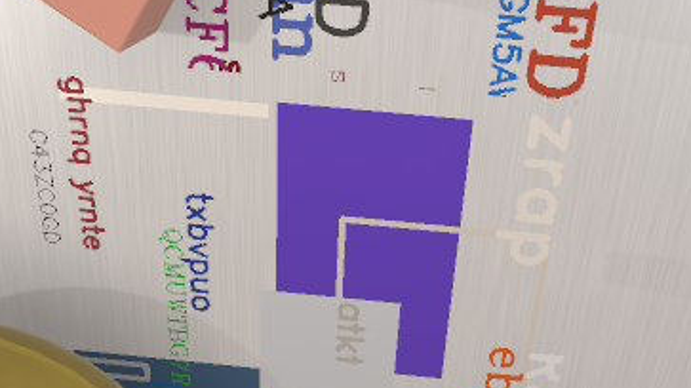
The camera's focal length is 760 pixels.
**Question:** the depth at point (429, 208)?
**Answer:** Point (429, 208) sits 260 mm from the camera.

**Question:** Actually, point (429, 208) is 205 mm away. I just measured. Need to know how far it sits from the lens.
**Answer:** Point (429, 208) is at a depth of 205 mm.

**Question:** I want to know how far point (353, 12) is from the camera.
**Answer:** The depth at point (353, 12) is 187 mm.

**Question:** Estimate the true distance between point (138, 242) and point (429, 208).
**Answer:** The distance from point (138, 242) to point (429, 208) is 84 mm.

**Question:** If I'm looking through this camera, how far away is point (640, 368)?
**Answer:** The depth of point (640, 368) is 216 mm.

